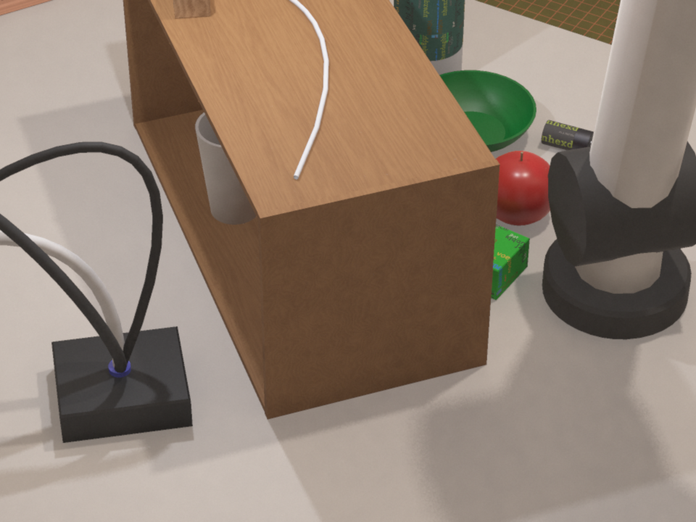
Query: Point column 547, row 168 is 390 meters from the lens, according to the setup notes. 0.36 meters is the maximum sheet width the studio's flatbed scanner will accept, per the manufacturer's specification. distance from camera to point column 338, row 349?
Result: about 1.78 meters
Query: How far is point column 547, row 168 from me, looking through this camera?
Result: It looks closer to 1.98 meters, so I'd double-check that 390 meters.
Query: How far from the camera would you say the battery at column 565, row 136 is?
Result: about 2.08 meters
